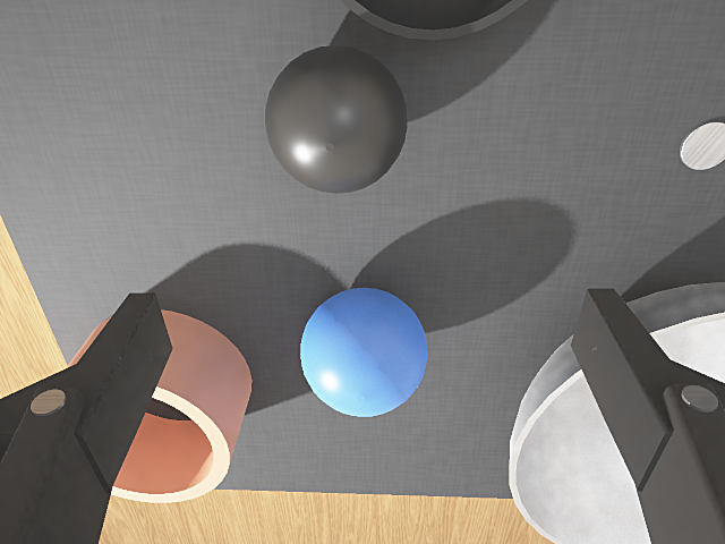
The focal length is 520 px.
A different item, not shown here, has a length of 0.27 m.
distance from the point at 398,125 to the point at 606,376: 0.11 m
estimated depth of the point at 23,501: 0.06 m
